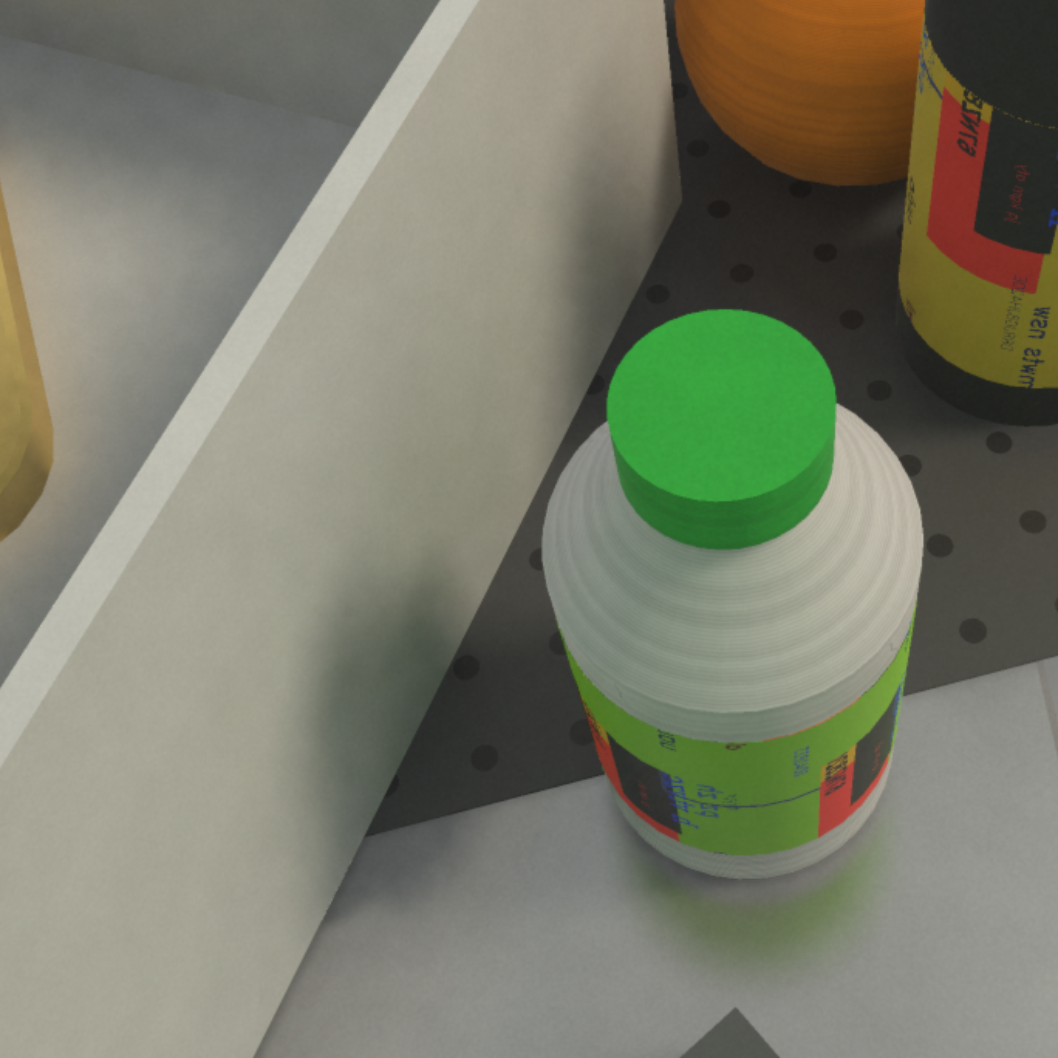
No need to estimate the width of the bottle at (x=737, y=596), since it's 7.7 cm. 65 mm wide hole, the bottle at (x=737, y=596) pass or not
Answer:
No.
